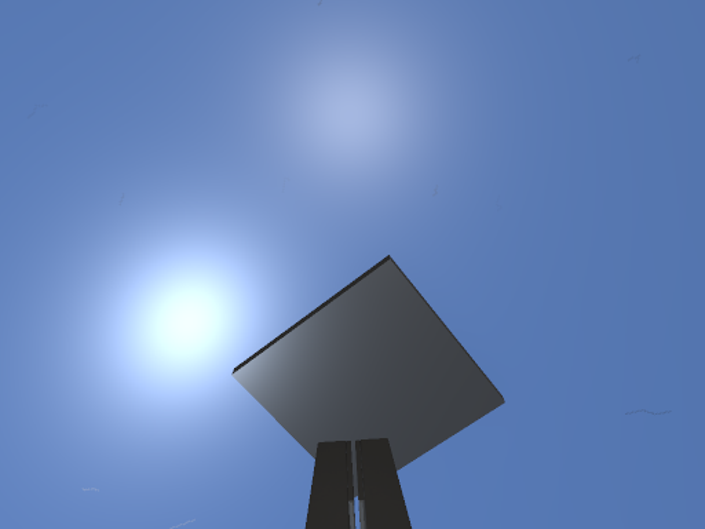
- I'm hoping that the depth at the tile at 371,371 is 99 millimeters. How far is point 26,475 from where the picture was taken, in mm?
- 146 millimeters.
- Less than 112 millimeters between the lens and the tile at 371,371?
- Nope.
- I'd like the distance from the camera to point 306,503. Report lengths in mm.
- 150 millimeters.
